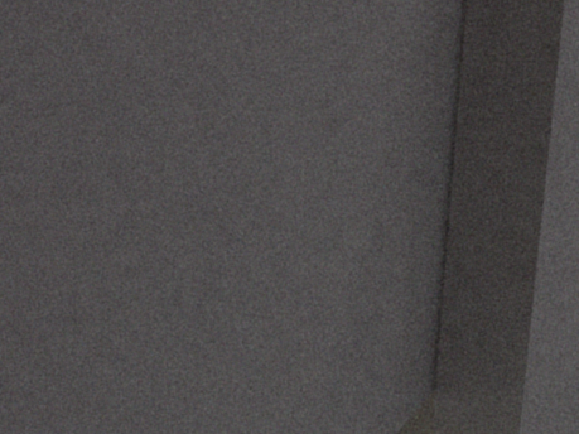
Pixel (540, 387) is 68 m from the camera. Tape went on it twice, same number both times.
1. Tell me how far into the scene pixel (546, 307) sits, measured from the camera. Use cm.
approx. 66.5 centimeters
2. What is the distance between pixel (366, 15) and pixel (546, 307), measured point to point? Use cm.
approx. 12.7 centimeters
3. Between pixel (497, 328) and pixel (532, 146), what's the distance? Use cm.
approx. 5.6 centimeters
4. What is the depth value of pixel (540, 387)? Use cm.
68 m can't be right. It looks like about 68.1 centimeters.
